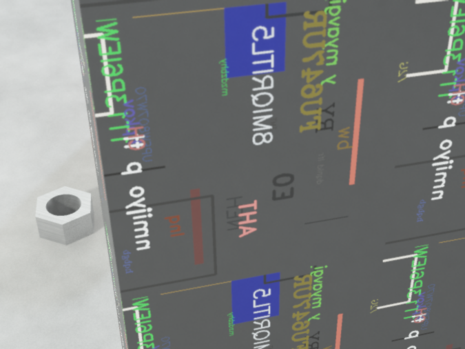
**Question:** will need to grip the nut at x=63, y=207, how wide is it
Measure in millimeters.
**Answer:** 34 mm

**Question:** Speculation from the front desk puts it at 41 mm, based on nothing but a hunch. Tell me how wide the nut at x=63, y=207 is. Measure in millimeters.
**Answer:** 34 mm

